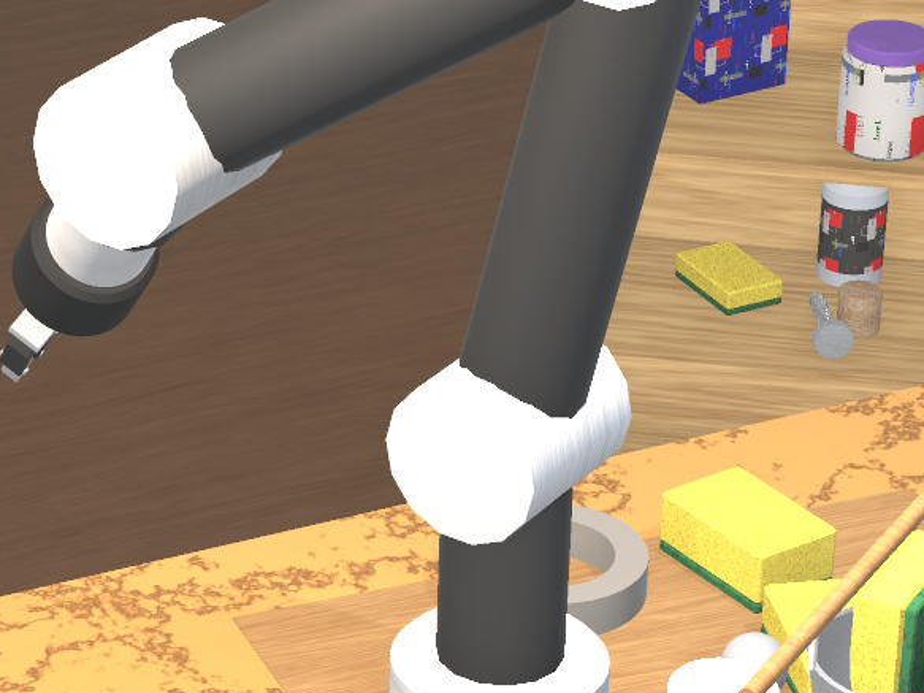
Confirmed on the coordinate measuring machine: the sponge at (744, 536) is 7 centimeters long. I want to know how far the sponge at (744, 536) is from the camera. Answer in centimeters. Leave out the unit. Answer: 178
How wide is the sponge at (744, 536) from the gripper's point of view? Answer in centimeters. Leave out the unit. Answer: 5
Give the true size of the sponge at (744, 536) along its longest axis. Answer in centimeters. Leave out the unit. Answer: 7
